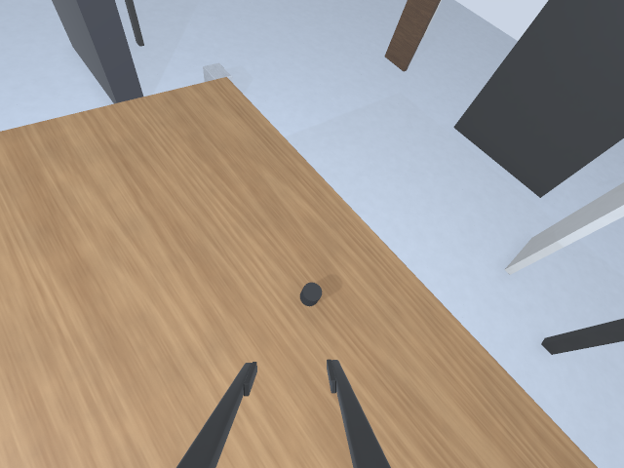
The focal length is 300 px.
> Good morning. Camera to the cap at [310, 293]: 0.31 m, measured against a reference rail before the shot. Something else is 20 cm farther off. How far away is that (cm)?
51 cm.
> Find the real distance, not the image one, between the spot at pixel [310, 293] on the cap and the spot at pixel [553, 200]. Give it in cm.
207.2 cm.
